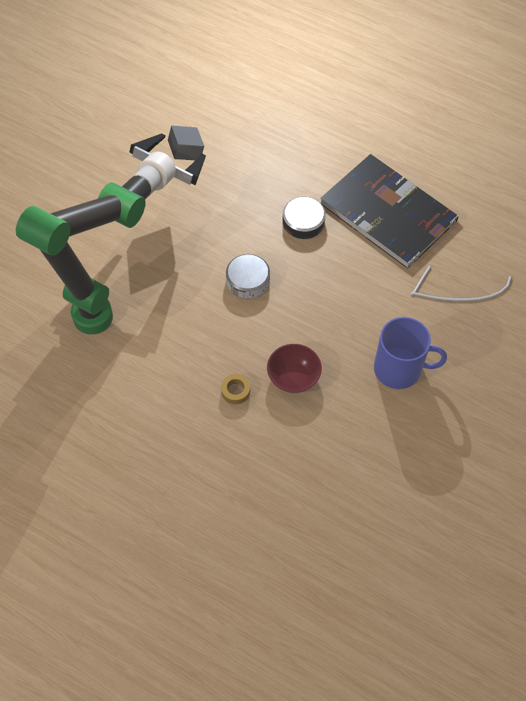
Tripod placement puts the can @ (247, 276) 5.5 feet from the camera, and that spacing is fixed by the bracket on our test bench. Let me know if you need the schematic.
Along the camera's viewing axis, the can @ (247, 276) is 5.5 feet out.
